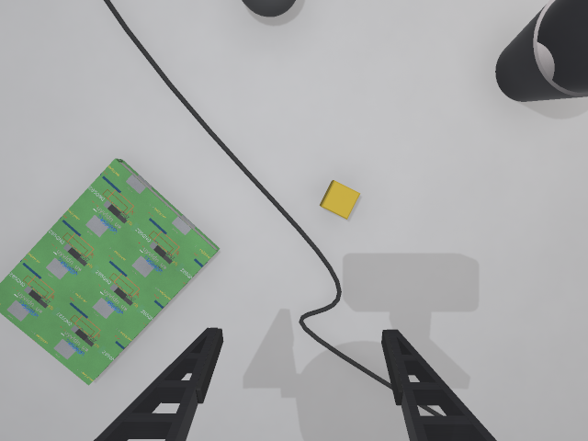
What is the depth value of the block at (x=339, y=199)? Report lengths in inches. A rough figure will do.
Approximately 13 in.
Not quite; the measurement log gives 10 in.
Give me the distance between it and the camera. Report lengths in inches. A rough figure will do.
10 in.
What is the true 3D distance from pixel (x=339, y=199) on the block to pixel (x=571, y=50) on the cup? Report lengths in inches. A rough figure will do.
Approximately 8 in.
